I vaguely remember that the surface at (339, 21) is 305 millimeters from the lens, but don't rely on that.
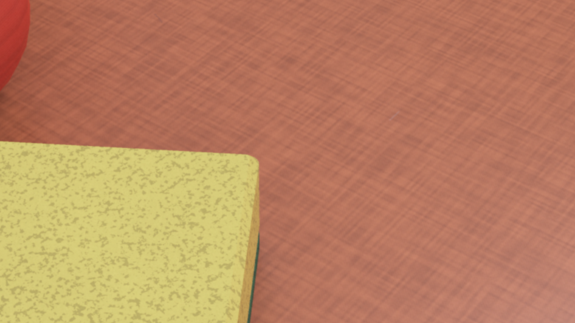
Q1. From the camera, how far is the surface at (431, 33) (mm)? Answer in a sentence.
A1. That's 369 millimeters.

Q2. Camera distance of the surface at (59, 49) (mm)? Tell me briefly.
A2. Looks like 362 millimeters.

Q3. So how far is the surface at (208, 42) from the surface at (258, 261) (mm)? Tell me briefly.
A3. Somewhere around 87 millimeters.

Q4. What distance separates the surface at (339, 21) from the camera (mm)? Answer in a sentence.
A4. Its depth is about 373 millimeters.

